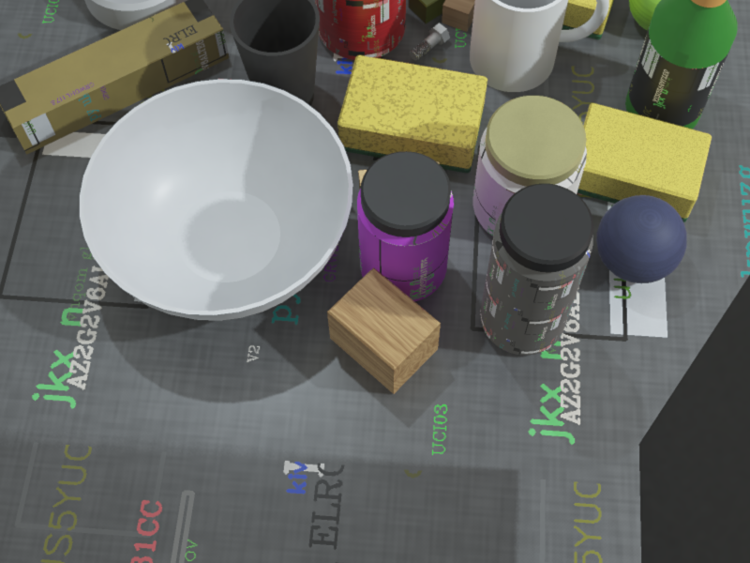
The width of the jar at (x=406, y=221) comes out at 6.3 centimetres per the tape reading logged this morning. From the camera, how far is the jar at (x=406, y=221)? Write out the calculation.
Real size = 6.3 cm (as stated)
Opposite edges: (358, 220), (450, 230)
Size in the image = sqrt((450 - 358)**2 + (230 - 220)**2) = 93 px
Focal length ~ 1110 px
Distance = focal length * real size / size in the image = 1110 * 6.3 / 93 = 75.2 cm
